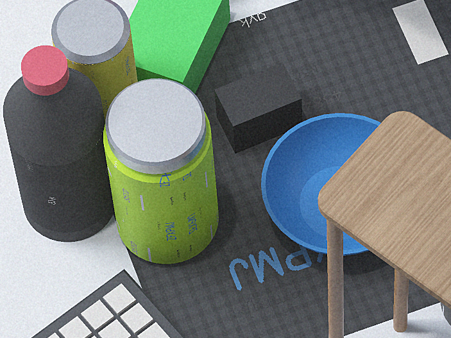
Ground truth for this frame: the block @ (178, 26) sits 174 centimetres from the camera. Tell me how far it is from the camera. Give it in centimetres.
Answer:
174
